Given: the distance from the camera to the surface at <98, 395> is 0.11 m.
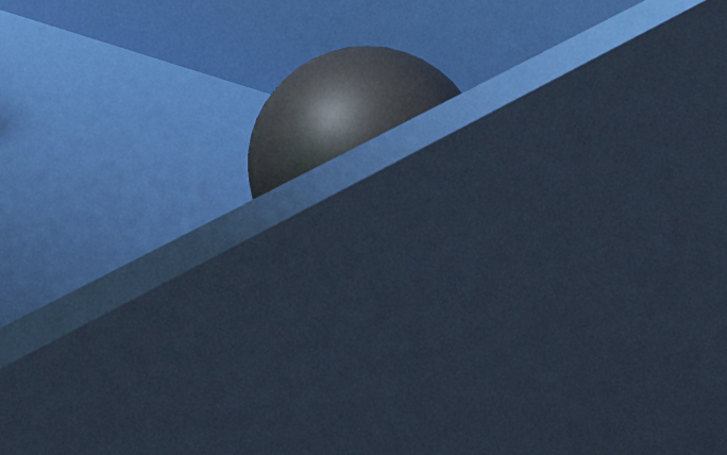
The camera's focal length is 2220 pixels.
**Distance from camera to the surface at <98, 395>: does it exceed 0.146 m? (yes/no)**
no

